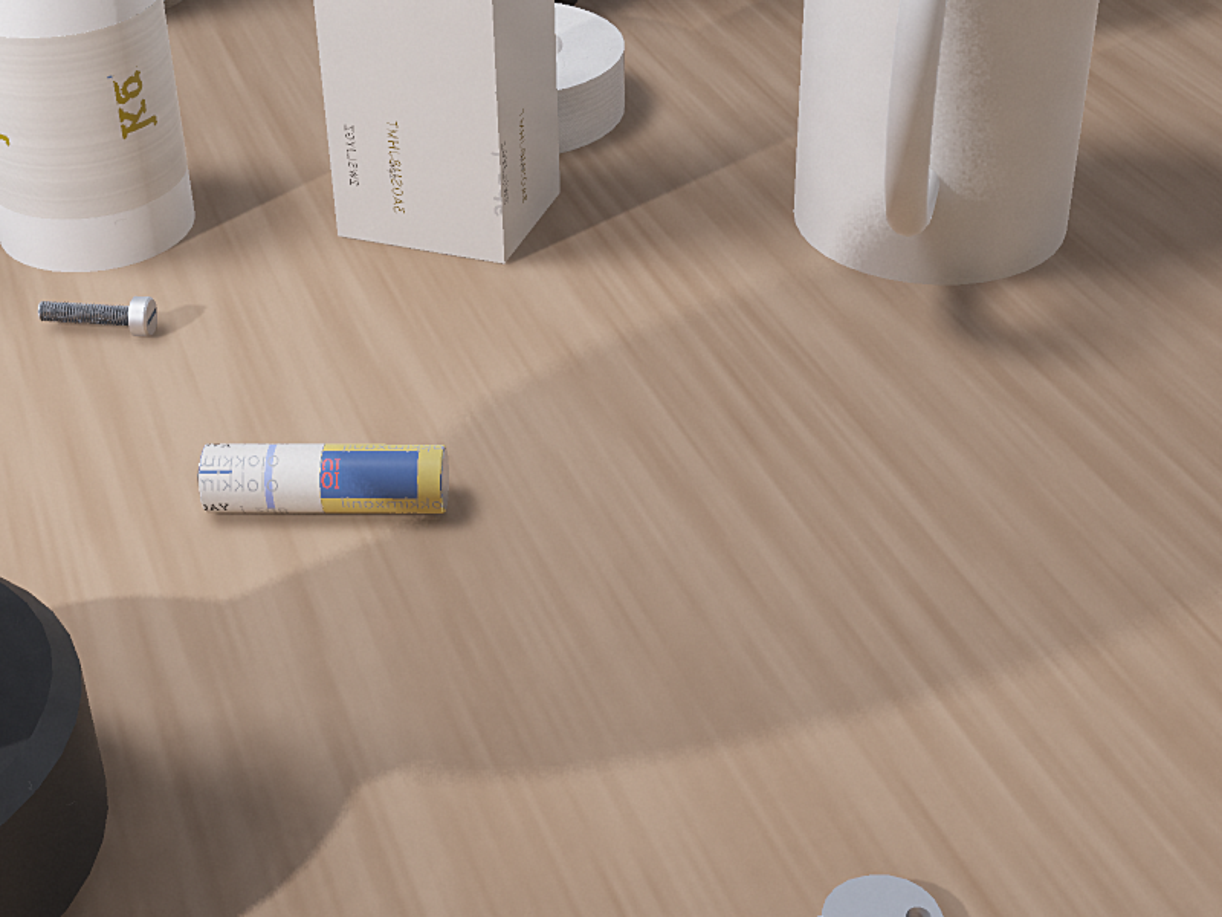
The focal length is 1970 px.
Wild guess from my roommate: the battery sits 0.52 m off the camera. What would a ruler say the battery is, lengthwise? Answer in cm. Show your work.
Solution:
Distance from the camera ≈ 40.1 cm
Opposite edges: (197, 477), (448, 479)
Size in pixels = √((448 − 197)² + (479 − 477)²) = 251 px
True size = distance from the camera × size in pixels / focal length = 40.1 × 251 / 1970 = 5.1 cm
